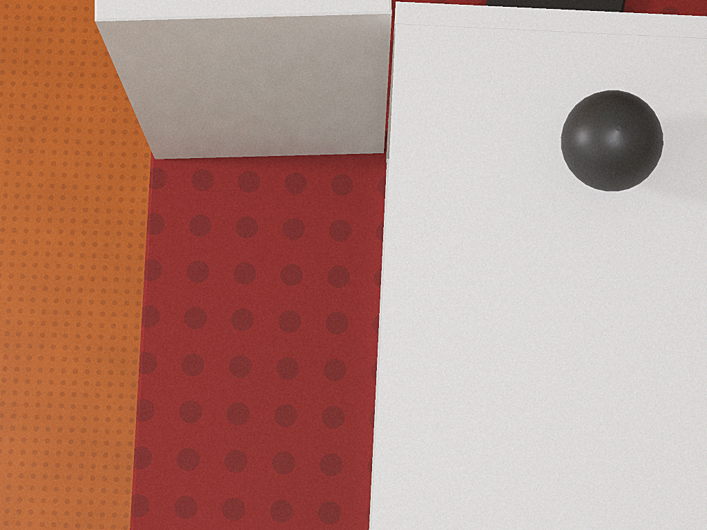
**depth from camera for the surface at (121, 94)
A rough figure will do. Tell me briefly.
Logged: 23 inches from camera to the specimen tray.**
The distance between the lens and the surface at (121, 94) is 76 inches.

